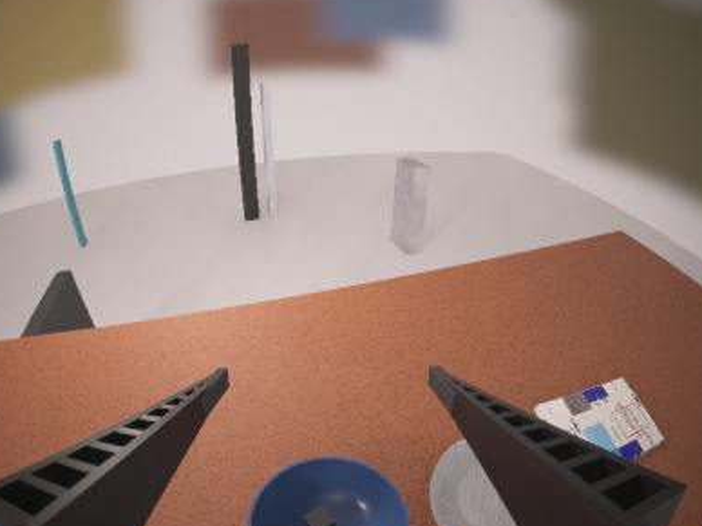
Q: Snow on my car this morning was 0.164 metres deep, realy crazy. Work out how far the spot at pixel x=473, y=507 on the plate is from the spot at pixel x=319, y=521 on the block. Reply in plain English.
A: It's about 0.16 metres.
